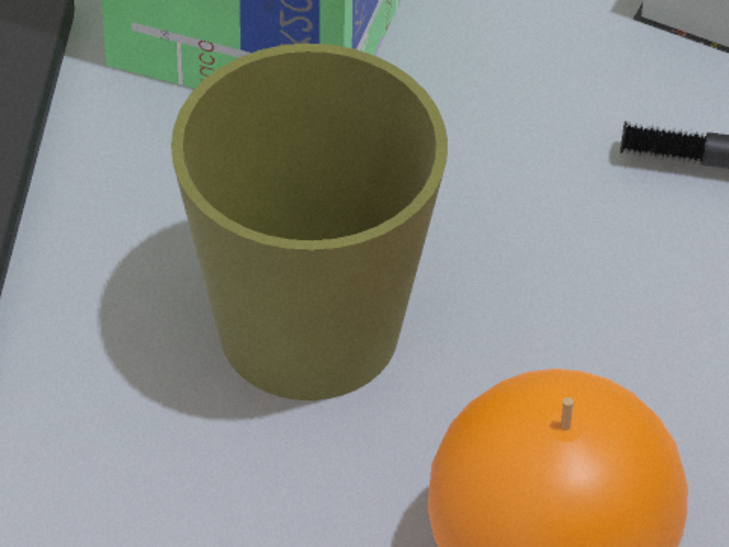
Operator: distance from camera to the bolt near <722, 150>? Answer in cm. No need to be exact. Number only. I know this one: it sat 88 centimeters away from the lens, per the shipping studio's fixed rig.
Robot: 88
